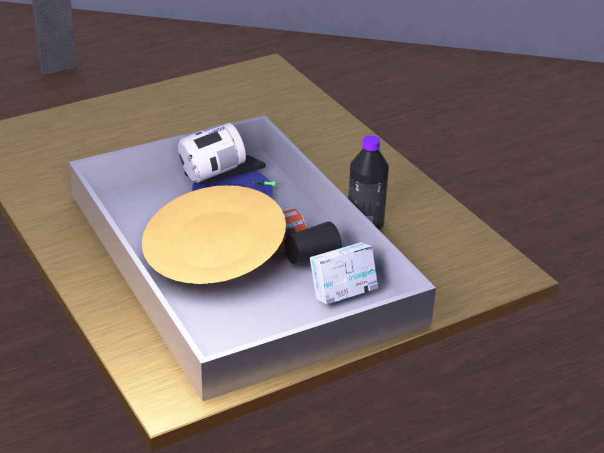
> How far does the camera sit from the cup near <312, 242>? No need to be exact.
It's 185 centimetres away.
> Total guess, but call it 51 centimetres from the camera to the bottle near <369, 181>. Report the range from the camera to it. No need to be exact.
About 193 centimetres.
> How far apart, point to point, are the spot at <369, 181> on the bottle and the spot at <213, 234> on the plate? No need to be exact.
Looks like 29 centimetres.
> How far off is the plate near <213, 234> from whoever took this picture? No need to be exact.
The camera is 186 centimetres from the plate near <213, 234>.
